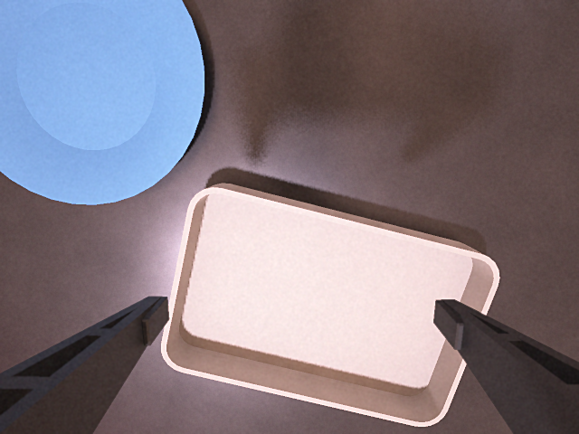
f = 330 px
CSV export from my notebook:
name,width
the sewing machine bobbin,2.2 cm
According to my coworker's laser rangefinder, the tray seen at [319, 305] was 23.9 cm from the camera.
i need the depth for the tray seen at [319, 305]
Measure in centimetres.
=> 23.9 cm
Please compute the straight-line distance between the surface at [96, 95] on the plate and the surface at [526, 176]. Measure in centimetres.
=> 28.8 cm
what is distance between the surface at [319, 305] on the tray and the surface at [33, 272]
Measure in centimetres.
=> 20.9 cm
